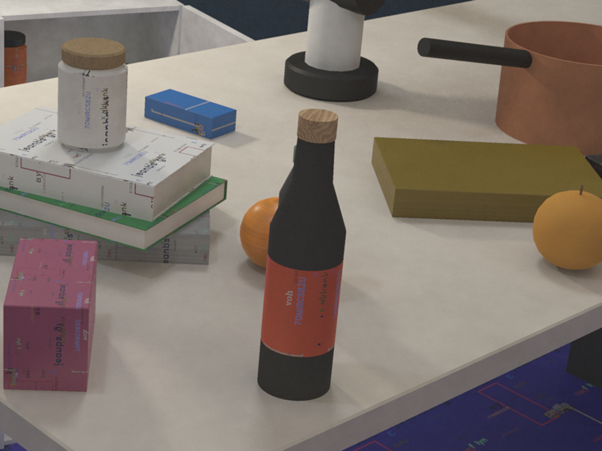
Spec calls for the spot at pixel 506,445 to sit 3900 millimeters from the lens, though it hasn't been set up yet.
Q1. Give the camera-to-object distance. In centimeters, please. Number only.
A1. 281.7

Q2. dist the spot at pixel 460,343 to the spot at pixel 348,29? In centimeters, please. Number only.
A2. 68.7

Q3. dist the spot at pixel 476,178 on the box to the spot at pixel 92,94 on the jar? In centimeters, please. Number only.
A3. 44.3

